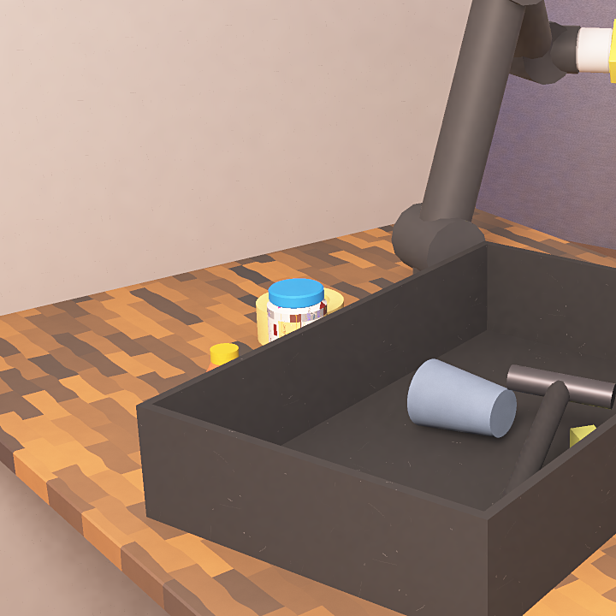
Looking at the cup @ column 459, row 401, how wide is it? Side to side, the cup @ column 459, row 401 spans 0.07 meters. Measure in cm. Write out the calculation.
Physical size ≈ 7.0 cm, as given
Answer: 7.0 cm
